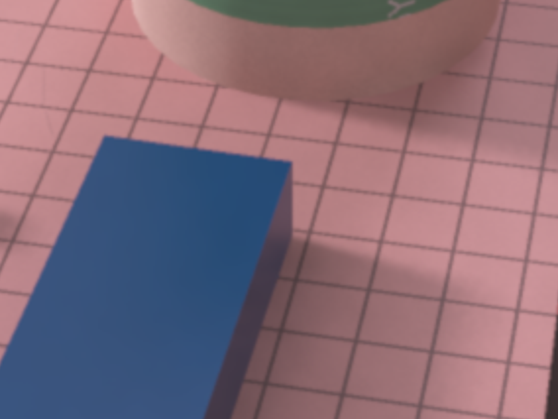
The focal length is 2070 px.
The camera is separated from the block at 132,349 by 0.283m.
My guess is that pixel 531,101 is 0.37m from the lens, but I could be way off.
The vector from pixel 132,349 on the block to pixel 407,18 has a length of 0.088m.
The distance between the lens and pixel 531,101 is 0.349m.
